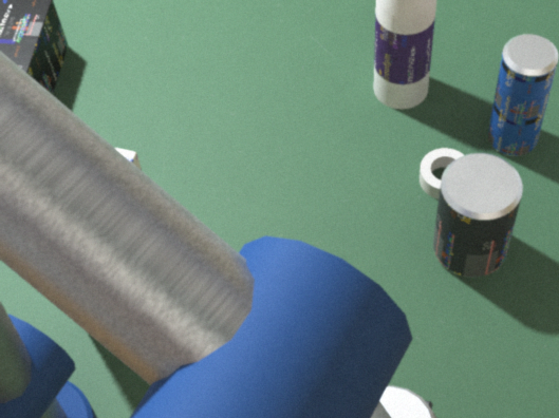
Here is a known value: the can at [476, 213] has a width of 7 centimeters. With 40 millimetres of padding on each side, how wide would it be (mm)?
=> That would be 150 millimetres.
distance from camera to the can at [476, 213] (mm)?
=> It's 897 millimetres away.
